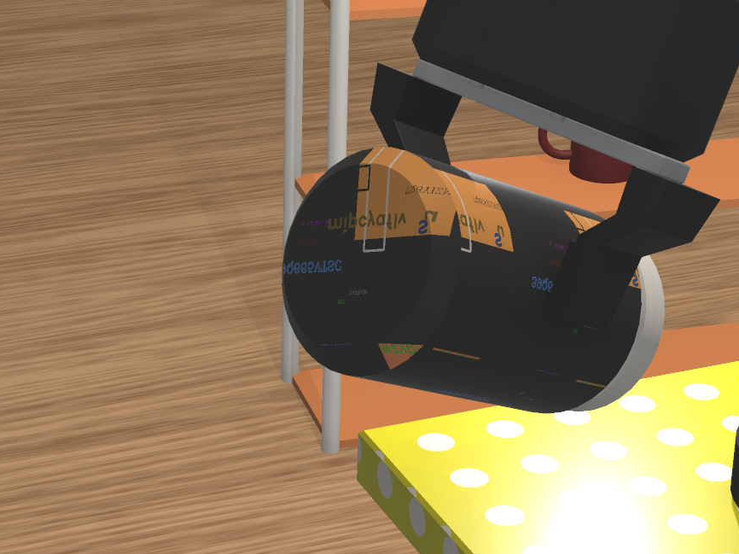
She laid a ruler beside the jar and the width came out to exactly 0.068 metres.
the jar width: 0.068 metres
